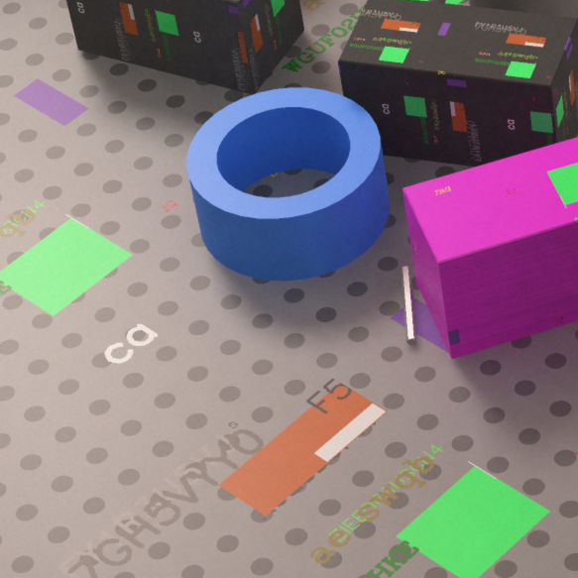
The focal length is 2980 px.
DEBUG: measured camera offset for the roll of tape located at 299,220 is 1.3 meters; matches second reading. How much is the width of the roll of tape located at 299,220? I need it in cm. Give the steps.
Distance = 130.0 cm (your figure)
Endpoints: (194, 204), (383, 164)
Apparent size = sqrt((383 - 194)**2 + (204 - 164)**2) = 193 px
Physical size = distance * apparent size / focal length = 130.0 * 193 / 2980 = 8.4 cm
